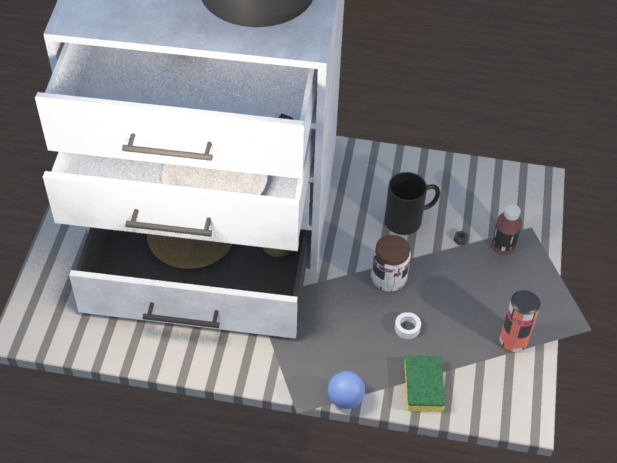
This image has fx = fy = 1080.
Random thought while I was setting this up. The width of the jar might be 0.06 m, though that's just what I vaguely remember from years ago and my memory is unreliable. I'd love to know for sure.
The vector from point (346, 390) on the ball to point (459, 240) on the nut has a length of 0.45 m.
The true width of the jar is 0.07 m.
